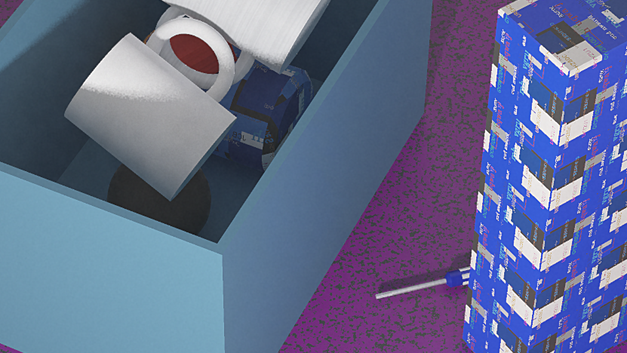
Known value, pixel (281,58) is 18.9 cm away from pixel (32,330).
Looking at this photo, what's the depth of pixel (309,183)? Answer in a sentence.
Measured from the camera, pixel (309,183) is 103.5 cm away.
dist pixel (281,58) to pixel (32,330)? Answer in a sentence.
Taking depth into account, pixel (281,58) and pixel (32,330) are 18.9 cm apart.
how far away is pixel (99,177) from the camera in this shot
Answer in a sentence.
Along the camera's viewing axis, pixel (99,177) is 116.1 cm out.
